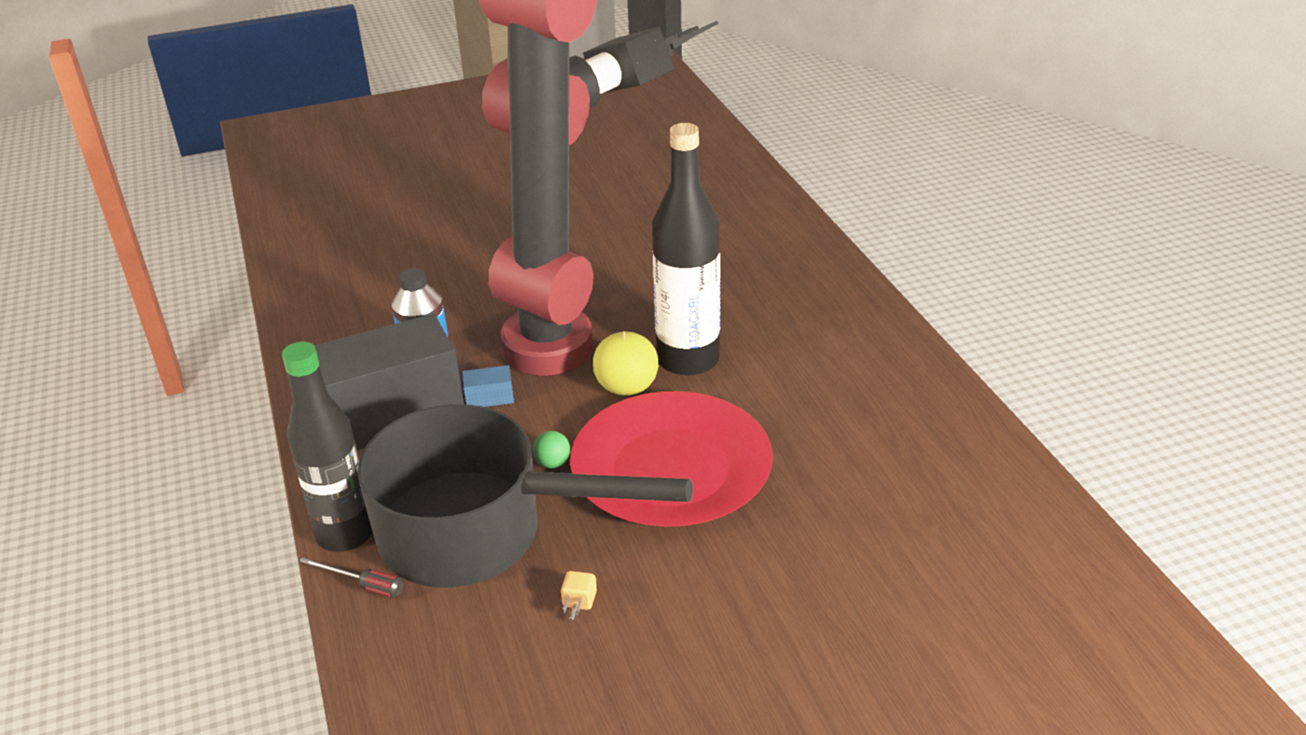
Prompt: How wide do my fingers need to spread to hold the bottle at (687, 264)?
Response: 7 centimetres.

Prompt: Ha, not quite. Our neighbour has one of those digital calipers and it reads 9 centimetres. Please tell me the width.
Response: 9 centimetres.

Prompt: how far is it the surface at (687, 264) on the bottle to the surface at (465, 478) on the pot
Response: 41 centimetres.

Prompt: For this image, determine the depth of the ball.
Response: 161 centimetres.

